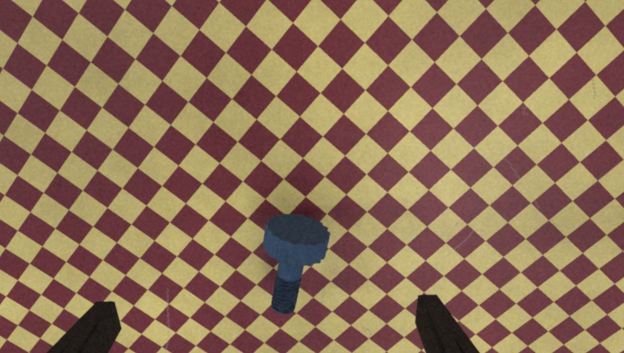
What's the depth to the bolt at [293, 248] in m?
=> The depth is 0.112 metres.
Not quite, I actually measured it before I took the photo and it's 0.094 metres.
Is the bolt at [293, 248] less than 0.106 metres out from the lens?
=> yes
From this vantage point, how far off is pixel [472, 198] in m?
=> 0.107 metres.
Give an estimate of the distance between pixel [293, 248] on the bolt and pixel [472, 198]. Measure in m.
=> Straight line: 0.049 metres.
